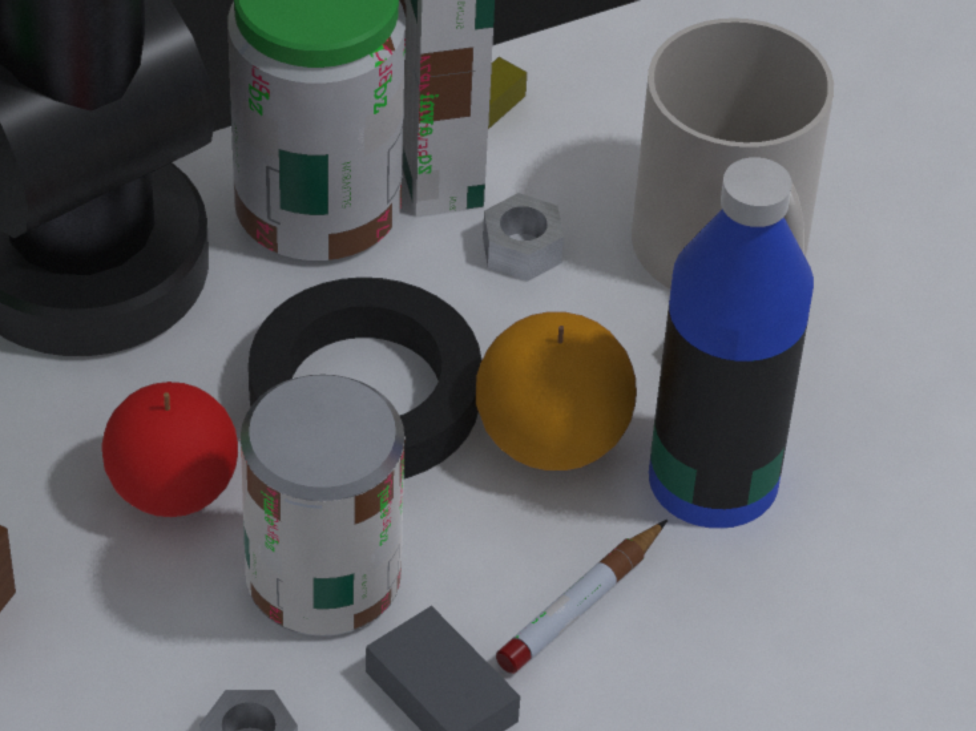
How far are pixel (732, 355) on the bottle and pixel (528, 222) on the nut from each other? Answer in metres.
0.24 meters
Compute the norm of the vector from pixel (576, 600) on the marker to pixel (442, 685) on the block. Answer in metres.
0.08 meters
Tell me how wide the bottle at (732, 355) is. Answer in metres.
0.06 meters
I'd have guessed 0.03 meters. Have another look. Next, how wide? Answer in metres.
0.06 meters
